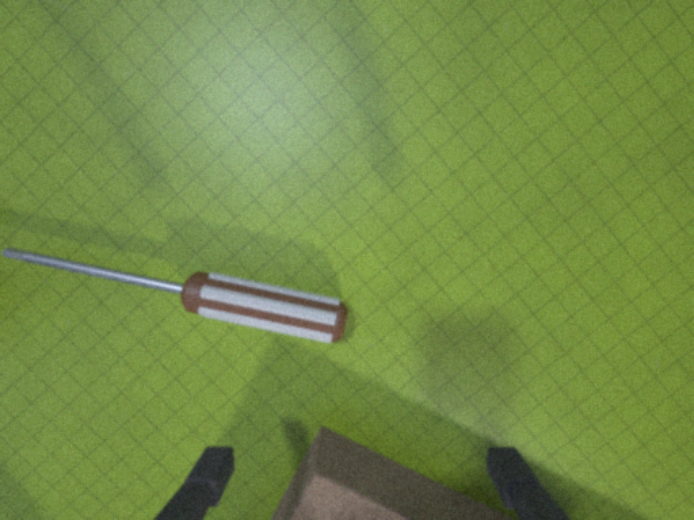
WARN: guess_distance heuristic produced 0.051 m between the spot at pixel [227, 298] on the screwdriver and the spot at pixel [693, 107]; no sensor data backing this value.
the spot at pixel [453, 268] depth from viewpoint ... 0.182 m
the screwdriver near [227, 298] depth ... 0.163 m
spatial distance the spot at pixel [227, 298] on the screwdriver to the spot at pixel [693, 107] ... 0.229 m
